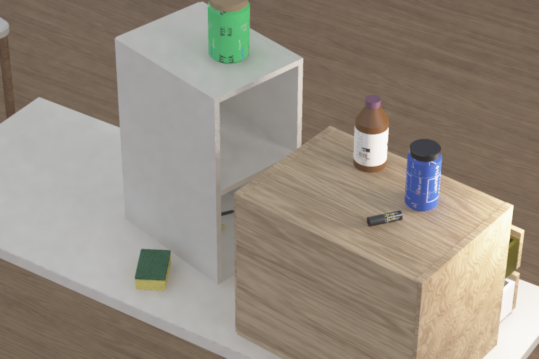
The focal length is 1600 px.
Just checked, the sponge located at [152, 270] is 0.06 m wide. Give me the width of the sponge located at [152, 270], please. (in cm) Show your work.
Physical size ≈ 6.0 cm (given)
There's nothing to calculate: the width is 6.0 cm.
